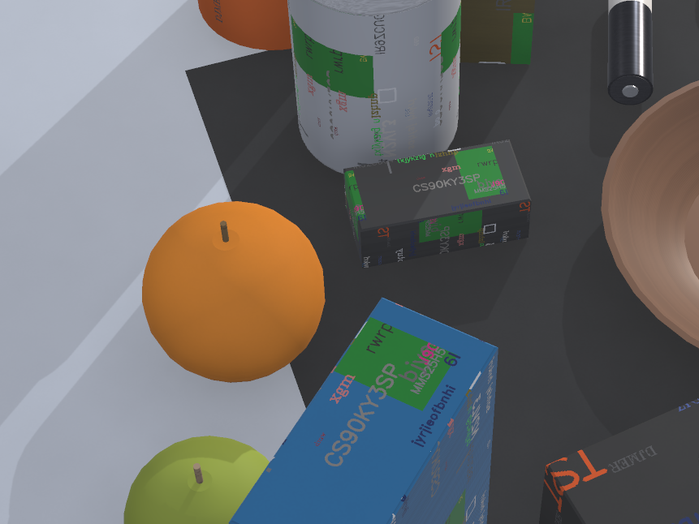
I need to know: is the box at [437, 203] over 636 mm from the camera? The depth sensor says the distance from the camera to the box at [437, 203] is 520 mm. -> no
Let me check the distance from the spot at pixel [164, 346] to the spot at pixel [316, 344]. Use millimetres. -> approximately 53 mm
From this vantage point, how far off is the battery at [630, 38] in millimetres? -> approximately 569 mm
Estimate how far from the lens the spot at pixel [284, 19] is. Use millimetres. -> approximately 575 mm
